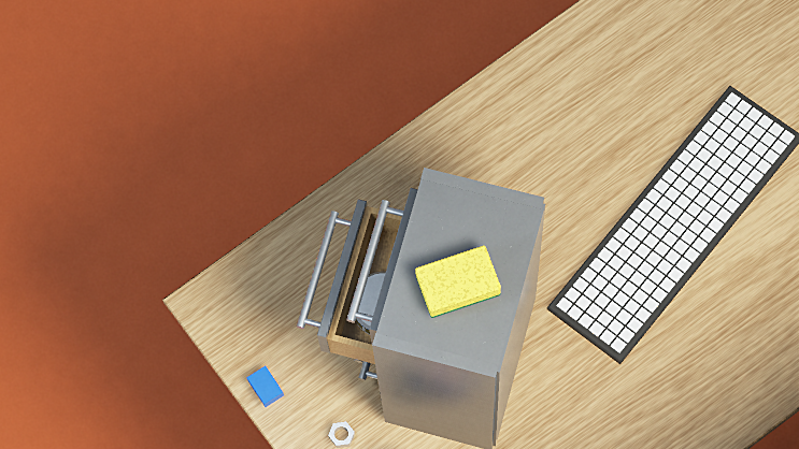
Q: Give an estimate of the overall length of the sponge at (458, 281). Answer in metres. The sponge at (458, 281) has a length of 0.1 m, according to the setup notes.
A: 0.1 m
